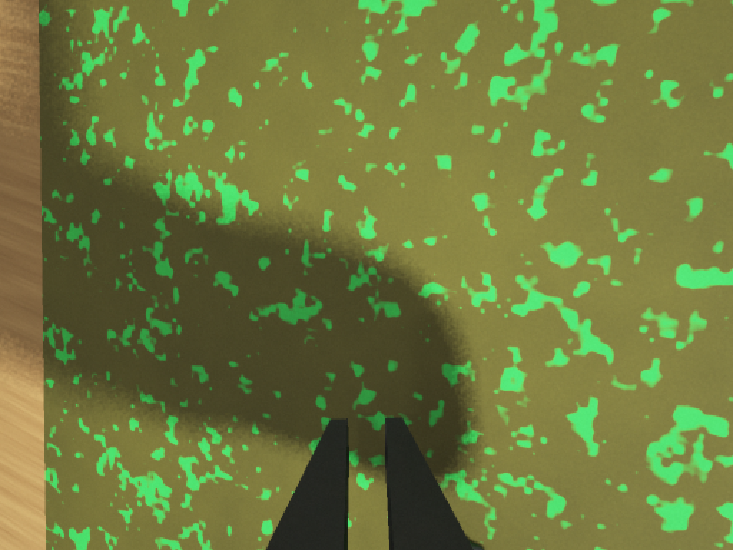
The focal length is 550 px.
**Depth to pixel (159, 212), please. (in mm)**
189 mm

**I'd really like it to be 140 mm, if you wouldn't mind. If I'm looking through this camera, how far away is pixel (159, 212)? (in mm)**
189 mm

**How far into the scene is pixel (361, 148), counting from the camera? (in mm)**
158 mm

